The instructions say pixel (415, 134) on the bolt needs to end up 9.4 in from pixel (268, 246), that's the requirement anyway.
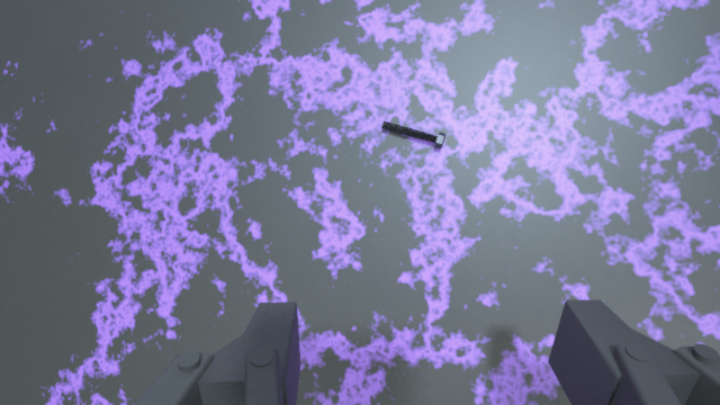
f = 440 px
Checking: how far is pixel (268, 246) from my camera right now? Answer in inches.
The depth is 8.1 in.

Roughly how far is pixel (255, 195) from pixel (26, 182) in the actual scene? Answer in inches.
Just about 5.2 in.

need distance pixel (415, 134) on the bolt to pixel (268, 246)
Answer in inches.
About 3.4 in, straight-line.

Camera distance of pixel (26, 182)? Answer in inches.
9.2 in from the camera.

